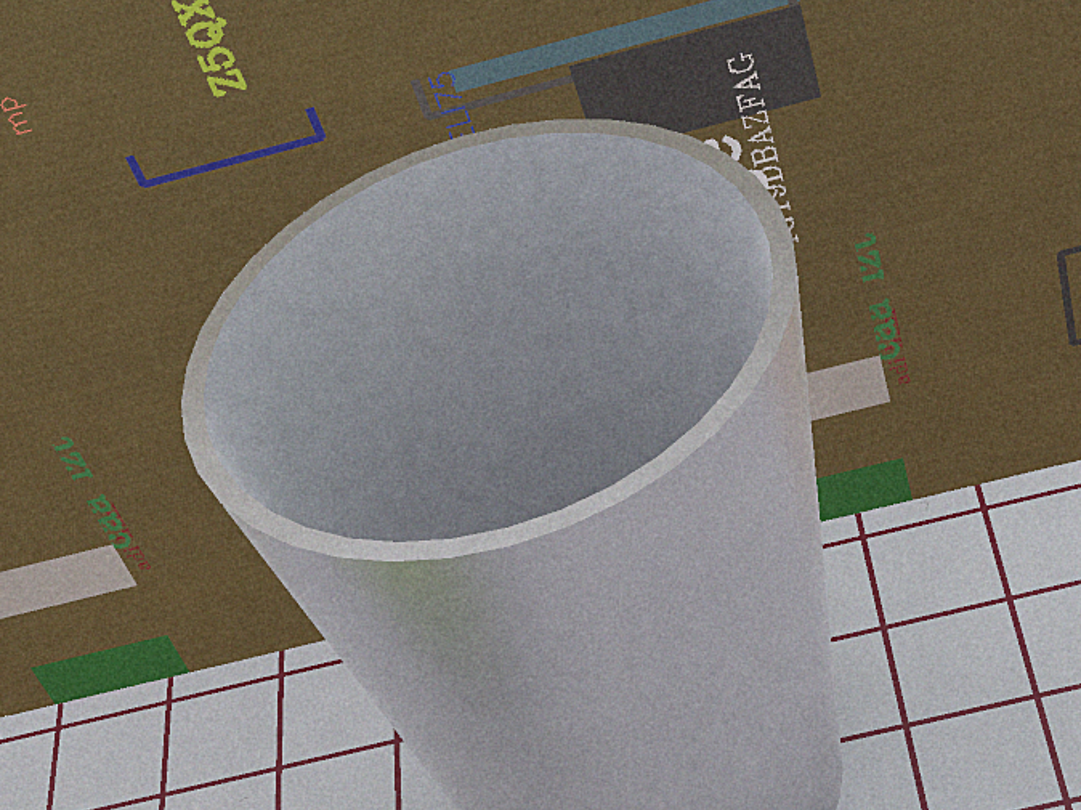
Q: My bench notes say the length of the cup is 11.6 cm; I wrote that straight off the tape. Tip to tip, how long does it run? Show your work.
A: Actual size ≈ 11.6 cm (given)
So the length is 11.6 cm.
